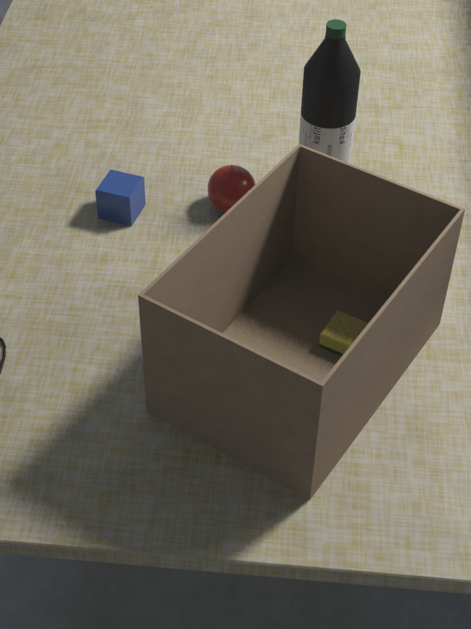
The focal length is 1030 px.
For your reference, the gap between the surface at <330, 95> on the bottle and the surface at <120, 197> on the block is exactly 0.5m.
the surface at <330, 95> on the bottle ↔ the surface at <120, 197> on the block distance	0.5m
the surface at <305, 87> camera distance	2.2m
